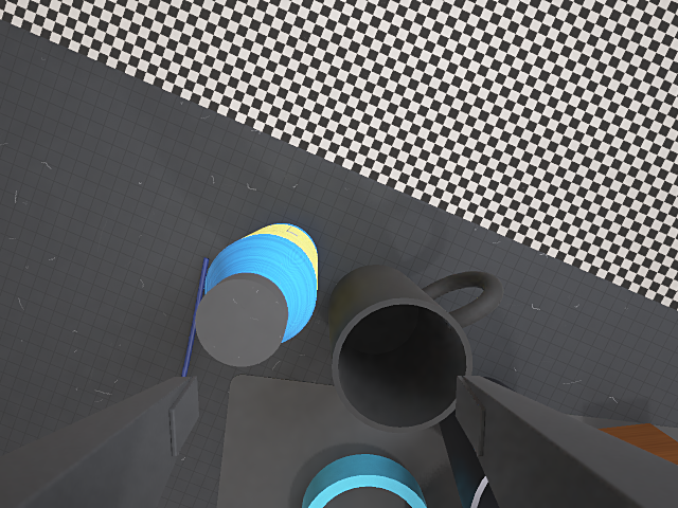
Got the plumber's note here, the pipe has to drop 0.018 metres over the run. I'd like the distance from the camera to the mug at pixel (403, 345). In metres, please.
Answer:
~0.301 metres
